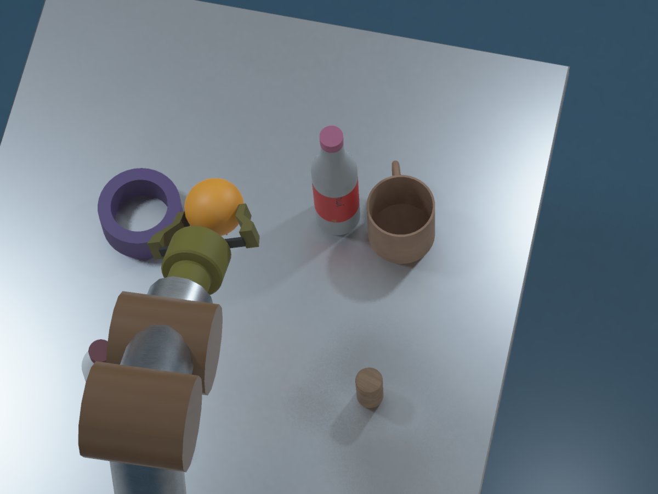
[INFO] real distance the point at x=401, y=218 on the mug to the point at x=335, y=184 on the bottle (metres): 0.17
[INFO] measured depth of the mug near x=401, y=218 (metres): 3.25
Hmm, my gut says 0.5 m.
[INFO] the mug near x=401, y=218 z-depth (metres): 3.25
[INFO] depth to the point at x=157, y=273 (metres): 3.23
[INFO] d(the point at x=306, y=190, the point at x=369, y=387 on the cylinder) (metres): 0.32
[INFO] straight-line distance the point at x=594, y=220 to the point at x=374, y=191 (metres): 0.99
